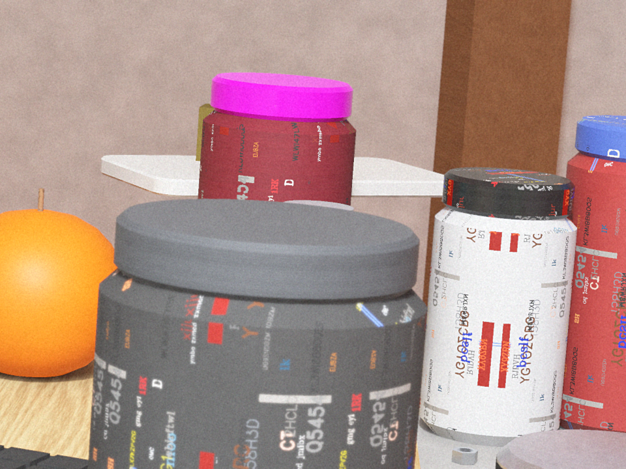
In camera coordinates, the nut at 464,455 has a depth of 95.7 centimetres.
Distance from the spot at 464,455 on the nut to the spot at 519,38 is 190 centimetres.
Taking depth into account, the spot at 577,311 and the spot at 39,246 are 23.7 centimetres apart.
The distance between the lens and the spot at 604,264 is 100.3 centimetres.
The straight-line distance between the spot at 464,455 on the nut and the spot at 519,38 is 190 centimetres.
